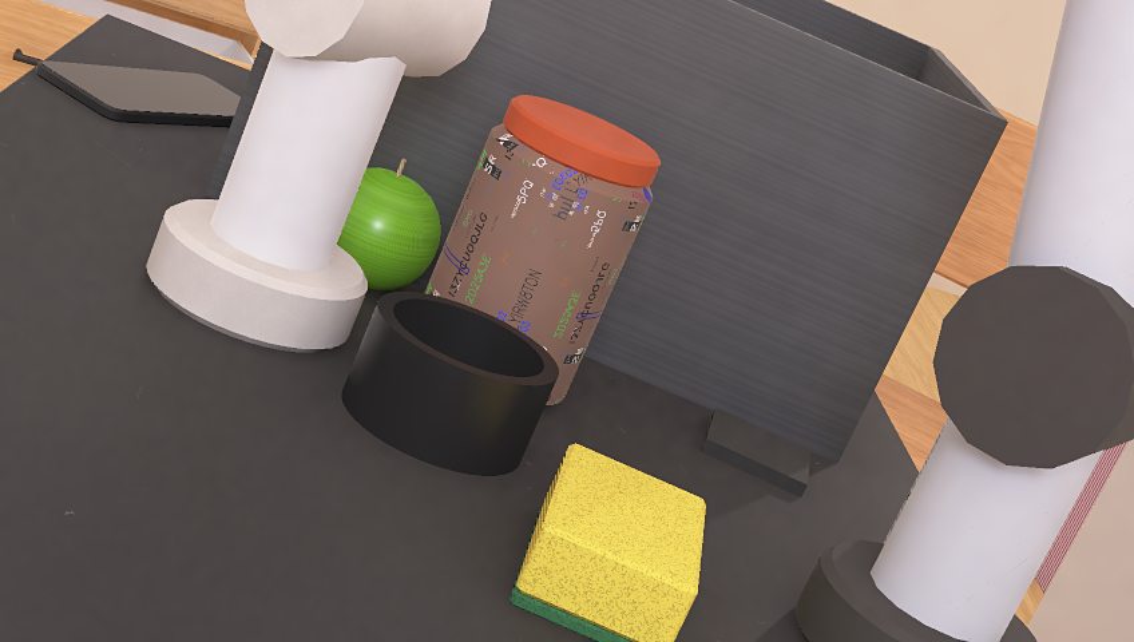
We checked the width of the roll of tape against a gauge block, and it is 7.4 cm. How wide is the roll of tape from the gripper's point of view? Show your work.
Actual size = 7.4 cm, as given
So the width is 7.4 cm.
